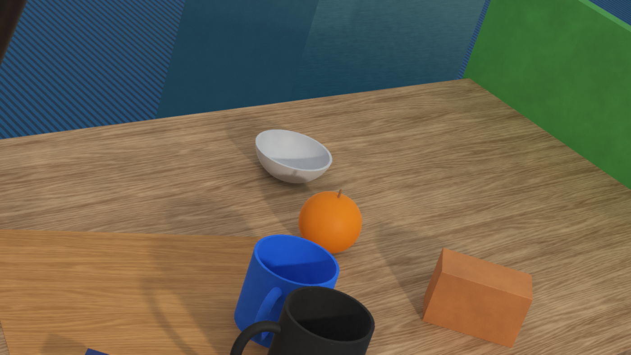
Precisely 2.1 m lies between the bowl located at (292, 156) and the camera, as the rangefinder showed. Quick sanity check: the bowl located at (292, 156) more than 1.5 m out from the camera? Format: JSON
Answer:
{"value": true}
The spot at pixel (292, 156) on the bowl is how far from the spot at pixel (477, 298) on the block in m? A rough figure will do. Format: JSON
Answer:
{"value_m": 0.4}
